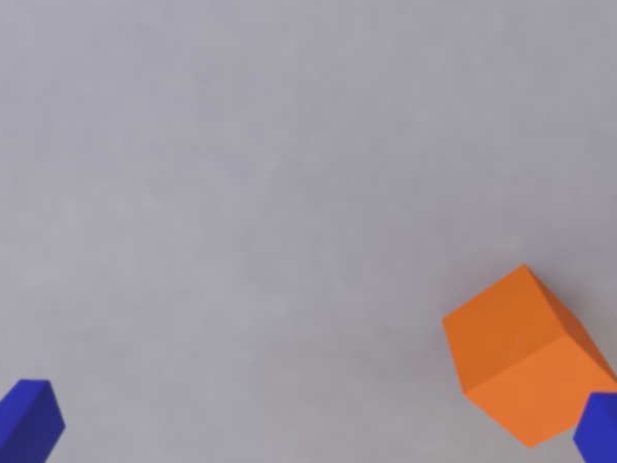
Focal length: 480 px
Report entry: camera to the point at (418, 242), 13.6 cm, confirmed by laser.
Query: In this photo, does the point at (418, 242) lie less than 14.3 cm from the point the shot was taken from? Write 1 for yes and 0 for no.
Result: 1
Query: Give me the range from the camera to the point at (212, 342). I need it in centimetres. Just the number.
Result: 15.9
